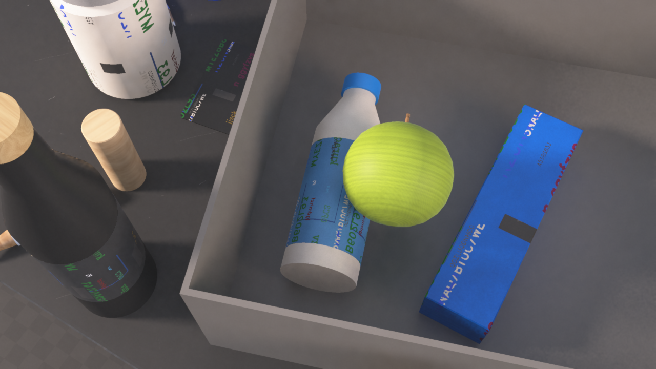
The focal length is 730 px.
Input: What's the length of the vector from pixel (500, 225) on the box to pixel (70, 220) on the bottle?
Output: 0.29 meters.
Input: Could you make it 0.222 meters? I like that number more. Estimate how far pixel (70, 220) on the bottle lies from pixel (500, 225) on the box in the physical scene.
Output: 0.29 meters.
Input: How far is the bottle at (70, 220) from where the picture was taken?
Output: 0.404 meters.
